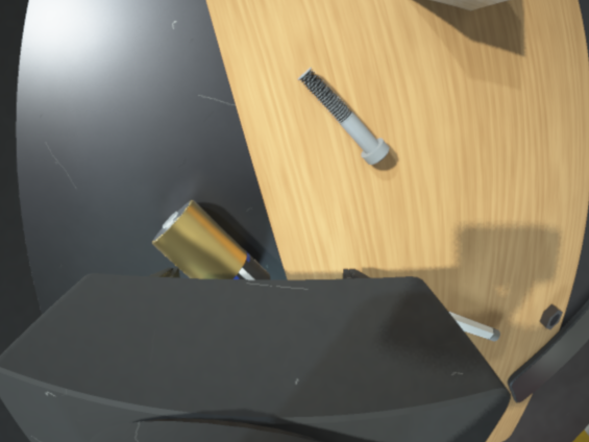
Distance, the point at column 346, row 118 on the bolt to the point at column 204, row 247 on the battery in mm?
78 millimeters.
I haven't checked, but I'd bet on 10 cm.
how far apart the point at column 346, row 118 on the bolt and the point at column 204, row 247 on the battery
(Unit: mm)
78 millimeters.
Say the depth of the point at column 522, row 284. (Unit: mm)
191 millimeters.
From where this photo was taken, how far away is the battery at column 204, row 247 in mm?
124 millimeters.
